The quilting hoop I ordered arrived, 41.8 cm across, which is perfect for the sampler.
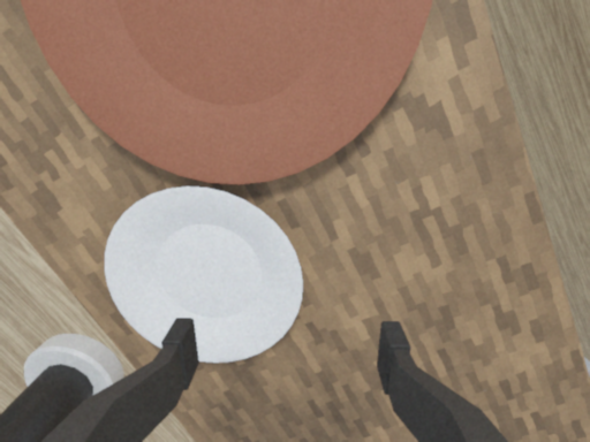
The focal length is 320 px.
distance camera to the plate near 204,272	28.2 cm.
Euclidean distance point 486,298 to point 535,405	13.9 cm.
